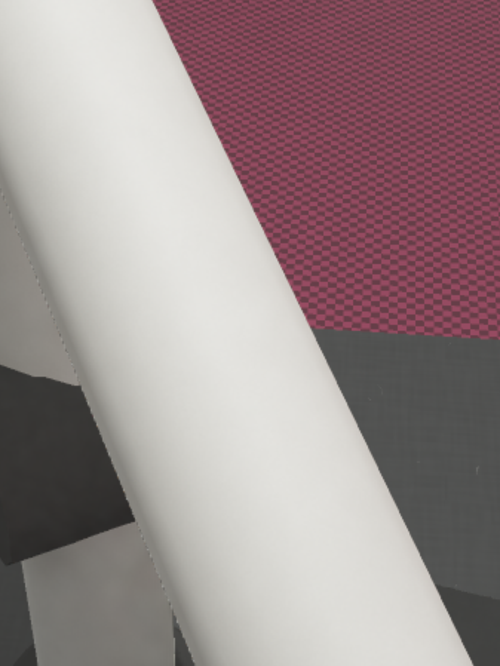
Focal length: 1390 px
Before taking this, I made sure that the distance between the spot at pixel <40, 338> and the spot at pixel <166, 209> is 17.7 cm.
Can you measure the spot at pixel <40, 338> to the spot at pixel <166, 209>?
17.7 cm
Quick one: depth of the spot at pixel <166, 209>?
about 41.9 cm
